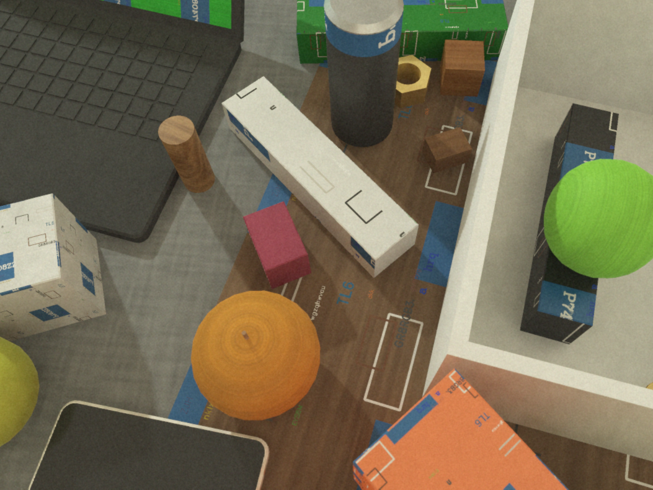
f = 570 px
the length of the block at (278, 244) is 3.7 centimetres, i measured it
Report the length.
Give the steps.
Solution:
Real span = 3.7 cm (from the question)
No estimate is needed, so the answer is 3.7 cm.
